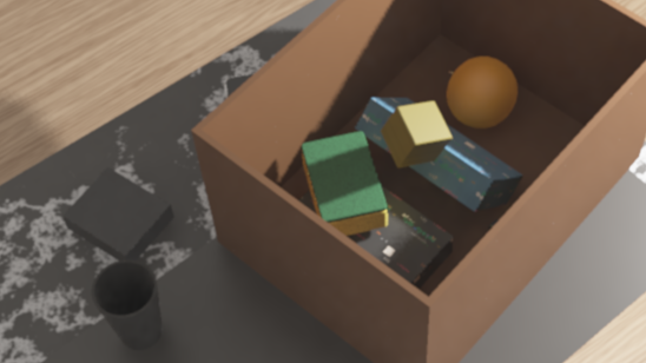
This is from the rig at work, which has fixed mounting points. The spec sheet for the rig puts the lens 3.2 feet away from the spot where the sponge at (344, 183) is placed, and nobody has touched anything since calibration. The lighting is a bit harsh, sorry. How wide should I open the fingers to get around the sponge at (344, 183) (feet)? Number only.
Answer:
0.2
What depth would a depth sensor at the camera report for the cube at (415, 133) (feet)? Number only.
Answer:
3.1
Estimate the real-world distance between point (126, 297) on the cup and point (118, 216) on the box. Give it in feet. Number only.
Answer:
0.3
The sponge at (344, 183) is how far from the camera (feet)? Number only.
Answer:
3.2
